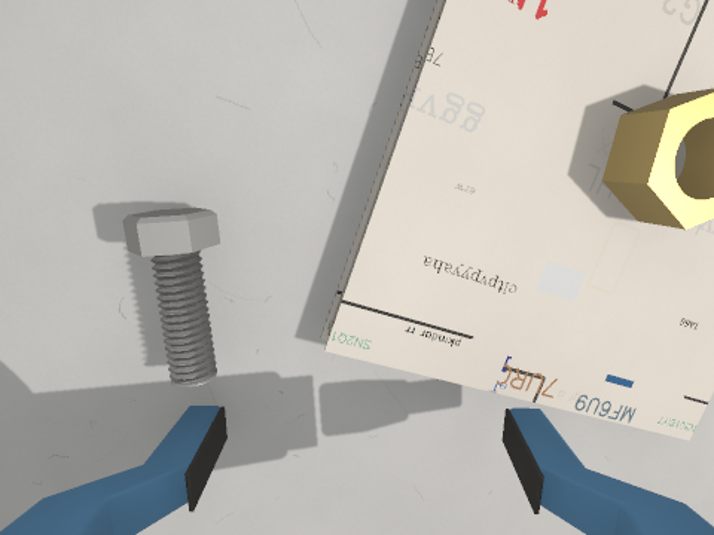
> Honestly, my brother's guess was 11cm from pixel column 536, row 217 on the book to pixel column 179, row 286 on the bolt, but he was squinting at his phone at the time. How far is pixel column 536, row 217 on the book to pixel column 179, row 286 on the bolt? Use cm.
A straight line from pixel column 536, row 217 on the book to pixel column 179, row 286 on the bolt would be 9.8 centimeters long.
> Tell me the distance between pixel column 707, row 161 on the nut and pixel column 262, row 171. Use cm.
The 3D distance between pixel column 707, row 161 on the nut and pixel column 262, row 171 comes to 12.5 centimeters.
